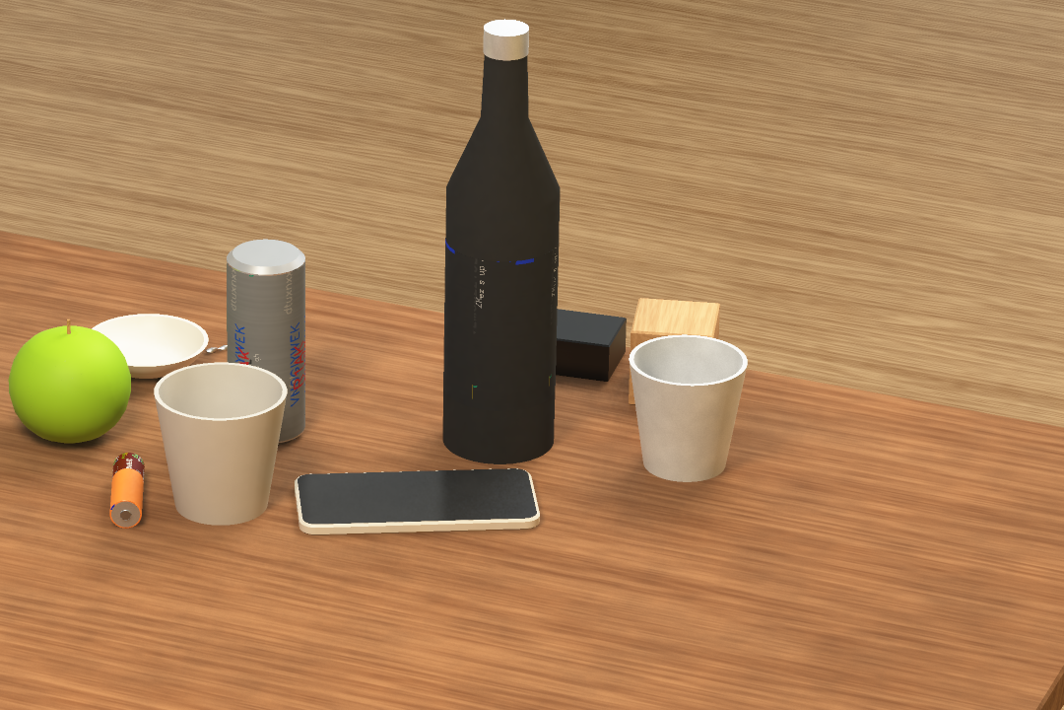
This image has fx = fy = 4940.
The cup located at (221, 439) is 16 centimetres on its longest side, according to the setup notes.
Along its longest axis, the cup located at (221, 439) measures 16 centimetres.
